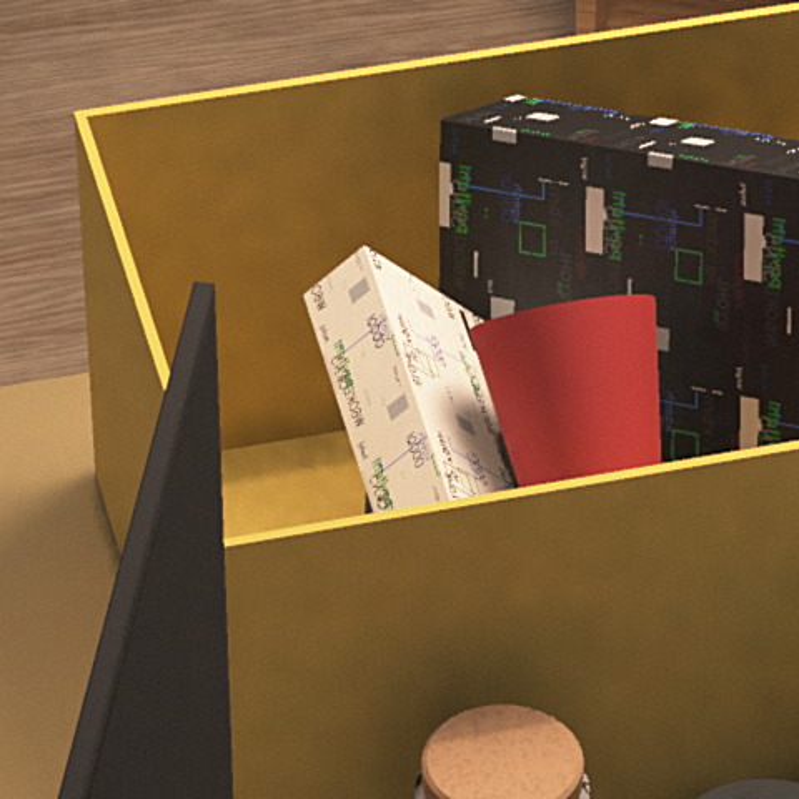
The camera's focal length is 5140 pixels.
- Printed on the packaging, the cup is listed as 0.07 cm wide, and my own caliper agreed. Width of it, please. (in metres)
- That 0.07 cm doesn't fit this picture. I'd estimate 0.07 m.
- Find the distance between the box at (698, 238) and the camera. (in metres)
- 2.27 m.
